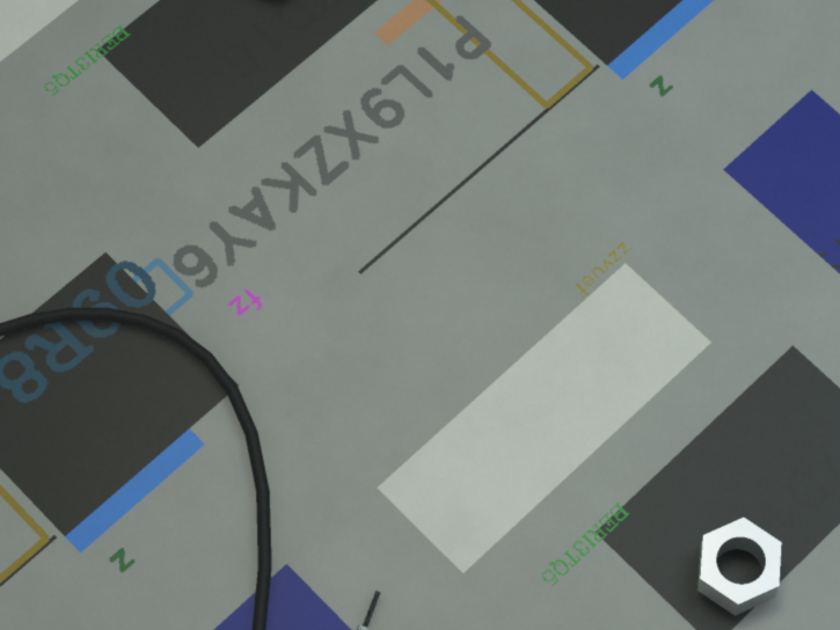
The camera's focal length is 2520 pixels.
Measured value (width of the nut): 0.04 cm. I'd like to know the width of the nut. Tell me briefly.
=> I think there's been a mix-up: it looks like 0.04 metres, not 0.04 cm.
